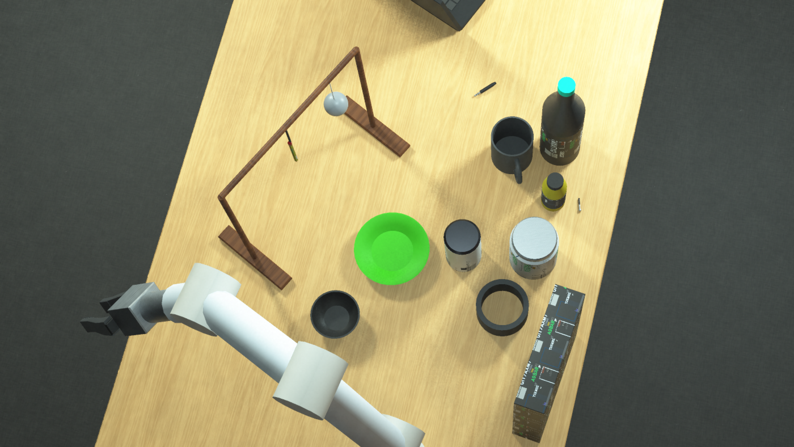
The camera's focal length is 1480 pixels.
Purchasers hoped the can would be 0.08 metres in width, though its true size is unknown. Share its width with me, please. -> about 0.06 metres
